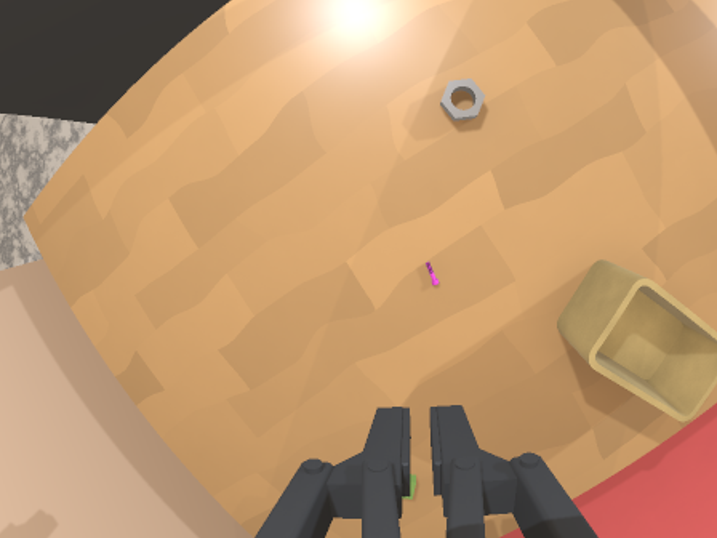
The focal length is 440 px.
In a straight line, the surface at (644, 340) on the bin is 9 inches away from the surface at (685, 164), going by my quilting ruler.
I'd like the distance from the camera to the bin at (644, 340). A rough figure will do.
18 inches
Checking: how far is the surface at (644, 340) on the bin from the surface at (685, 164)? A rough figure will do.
9 inches
